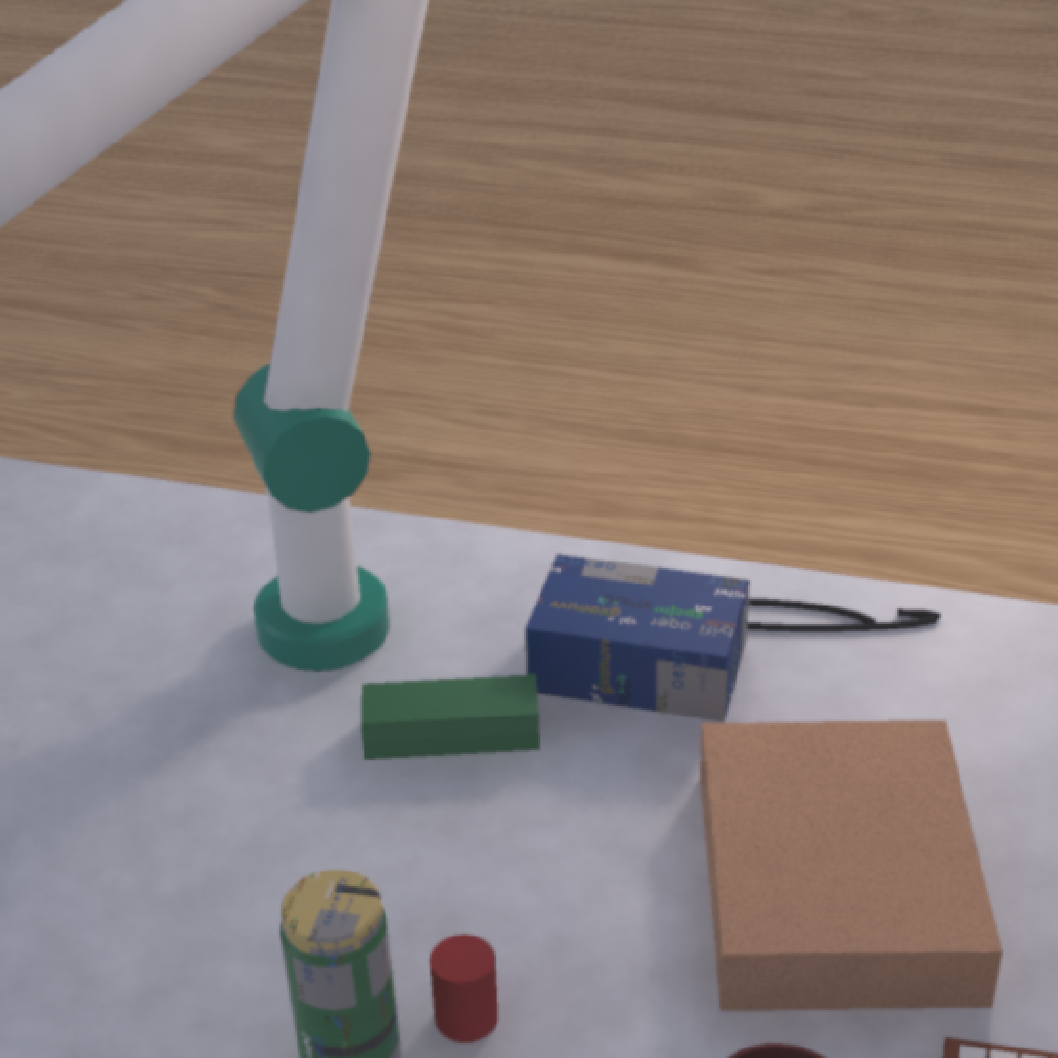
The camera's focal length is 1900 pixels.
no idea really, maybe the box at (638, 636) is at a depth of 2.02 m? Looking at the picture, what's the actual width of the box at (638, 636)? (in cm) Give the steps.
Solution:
Distance ≈ 149.6 cm
Endpoints: (625, 706), (644, 568)
Size in the image = √((644 − 625)² + (706 − 568)²) = 139 px
True size = distance × size in the image ÷ focal length = 149.6 × 139 ÷ 1900 = 10.9 cm
